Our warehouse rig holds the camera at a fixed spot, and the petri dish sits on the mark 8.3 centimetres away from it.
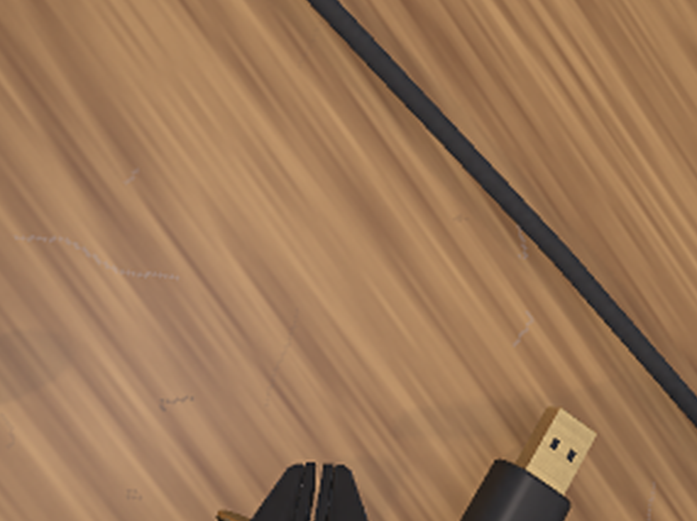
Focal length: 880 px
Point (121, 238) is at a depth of 14 centimetres.
